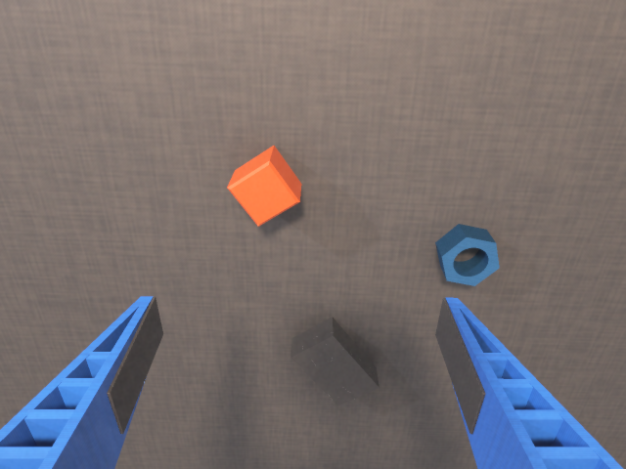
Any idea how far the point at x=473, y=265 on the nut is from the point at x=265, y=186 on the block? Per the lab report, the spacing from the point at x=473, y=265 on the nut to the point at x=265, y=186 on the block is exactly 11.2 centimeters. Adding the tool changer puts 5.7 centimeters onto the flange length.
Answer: 11.2 centimeters.
